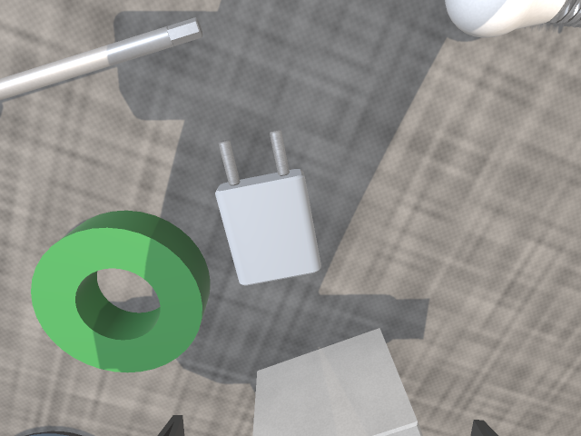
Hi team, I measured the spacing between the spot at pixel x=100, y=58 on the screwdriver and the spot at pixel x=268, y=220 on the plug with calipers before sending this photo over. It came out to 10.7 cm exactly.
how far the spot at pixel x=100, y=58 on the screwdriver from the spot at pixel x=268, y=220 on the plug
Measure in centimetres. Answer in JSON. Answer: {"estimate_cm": 10.7}
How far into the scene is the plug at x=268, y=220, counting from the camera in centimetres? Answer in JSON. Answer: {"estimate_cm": 20.1}
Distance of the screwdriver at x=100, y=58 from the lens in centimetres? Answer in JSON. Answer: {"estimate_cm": 17.5}
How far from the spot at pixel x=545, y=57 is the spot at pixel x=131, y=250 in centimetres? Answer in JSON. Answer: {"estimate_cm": 23}
